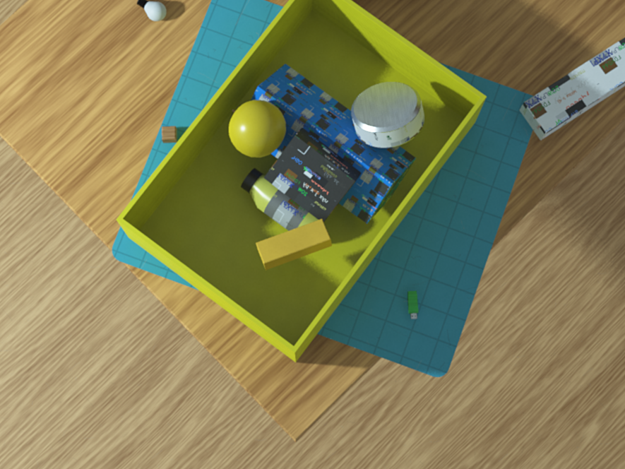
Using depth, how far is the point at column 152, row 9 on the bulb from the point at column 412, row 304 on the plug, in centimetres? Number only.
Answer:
50
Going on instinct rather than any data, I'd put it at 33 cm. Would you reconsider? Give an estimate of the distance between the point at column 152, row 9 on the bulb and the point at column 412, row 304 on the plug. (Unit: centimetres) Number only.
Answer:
50
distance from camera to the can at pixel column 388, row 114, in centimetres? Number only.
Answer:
171
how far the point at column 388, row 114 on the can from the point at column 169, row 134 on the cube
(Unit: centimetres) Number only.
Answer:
29
